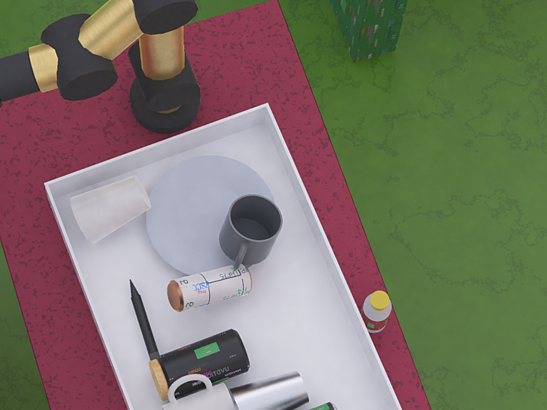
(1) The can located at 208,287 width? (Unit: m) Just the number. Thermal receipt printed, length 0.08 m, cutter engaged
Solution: 0.05
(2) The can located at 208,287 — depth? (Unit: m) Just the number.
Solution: 2.76
